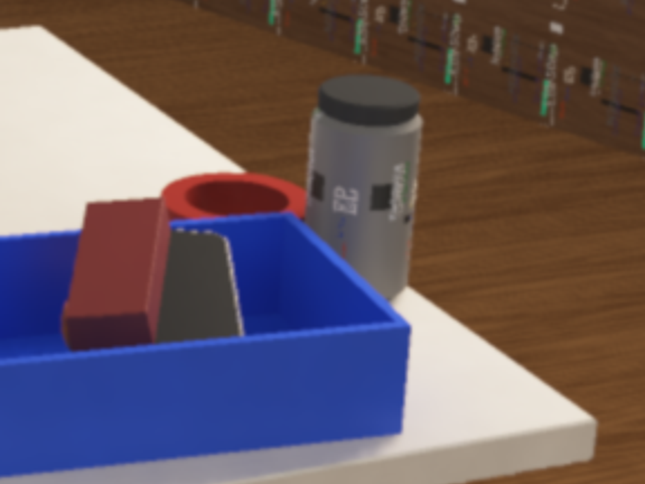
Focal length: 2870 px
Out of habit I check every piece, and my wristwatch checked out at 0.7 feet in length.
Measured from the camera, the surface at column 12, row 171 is 7.3 feet away.
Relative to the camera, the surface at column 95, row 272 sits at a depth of 5.9 feet.
